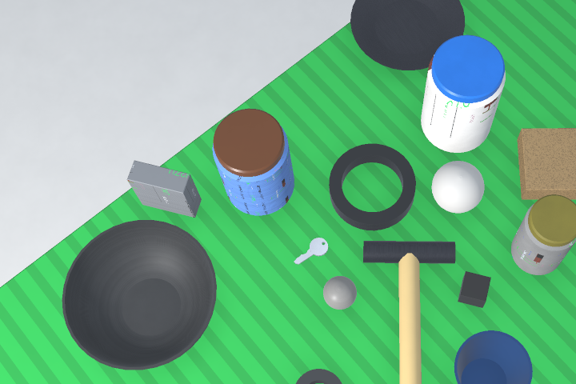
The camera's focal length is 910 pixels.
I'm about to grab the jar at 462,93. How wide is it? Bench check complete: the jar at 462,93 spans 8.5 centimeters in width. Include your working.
Physical size ≈ 8.5 cm (as stated)
There's nothing to calculate: the width is 8.5 cm.
